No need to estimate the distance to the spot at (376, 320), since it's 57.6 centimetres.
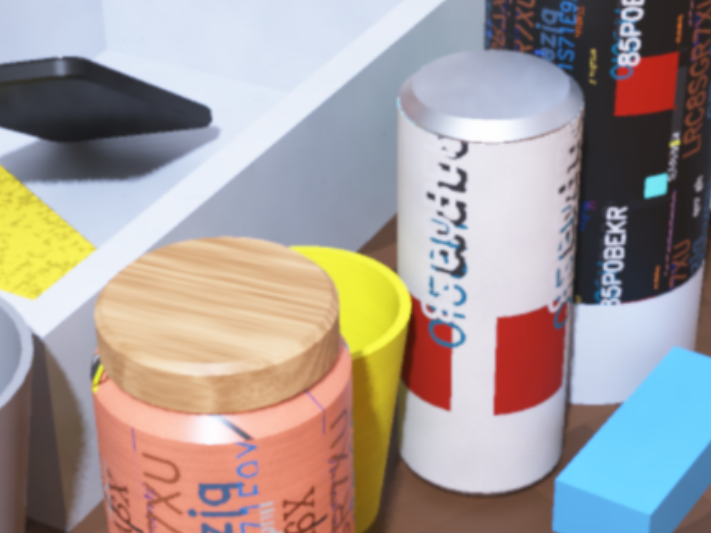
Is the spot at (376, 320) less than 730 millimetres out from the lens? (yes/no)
Yes

